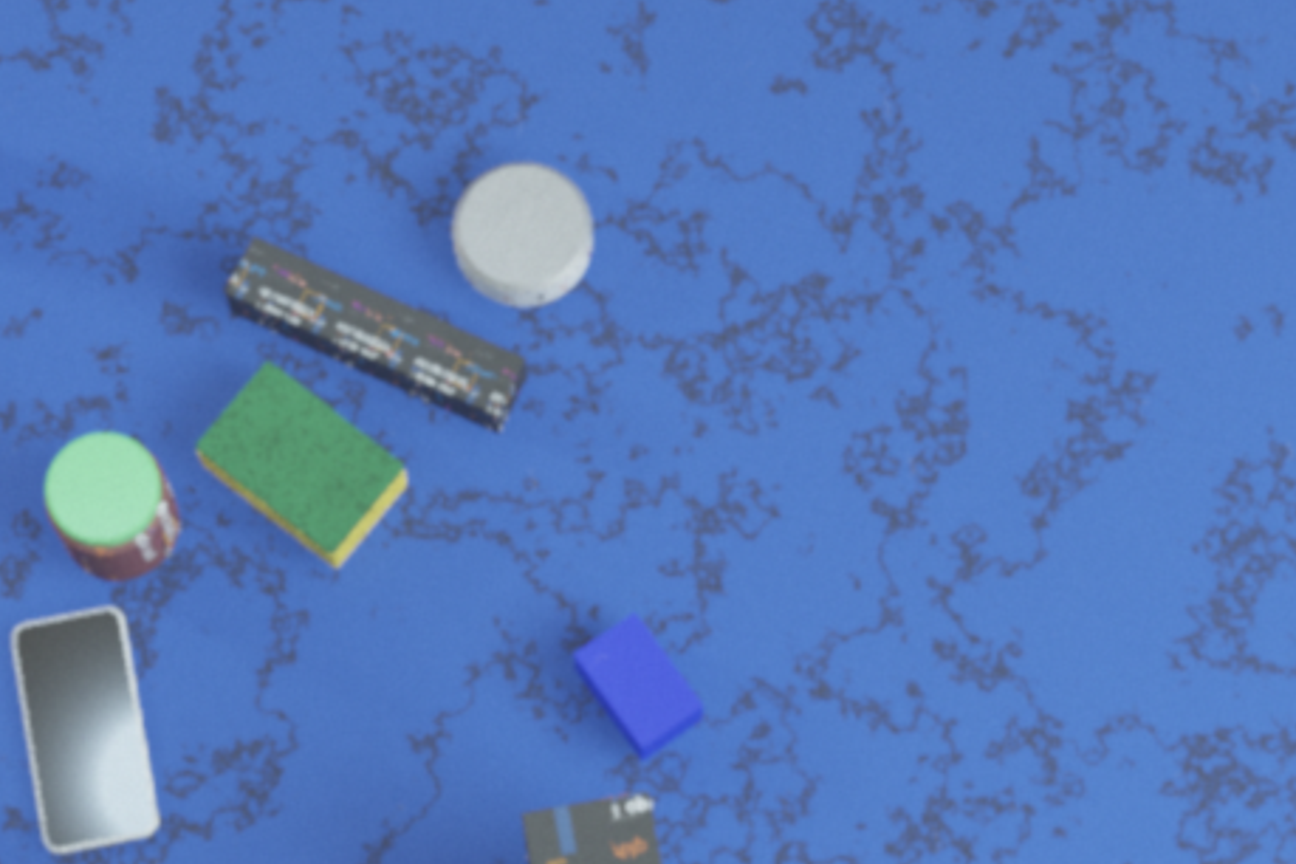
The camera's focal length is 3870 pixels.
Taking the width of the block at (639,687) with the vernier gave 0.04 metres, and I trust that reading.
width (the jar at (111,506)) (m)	0.06
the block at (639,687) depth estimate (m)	1.89
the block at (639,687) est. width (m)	0.04
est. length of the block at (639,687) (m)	0.06
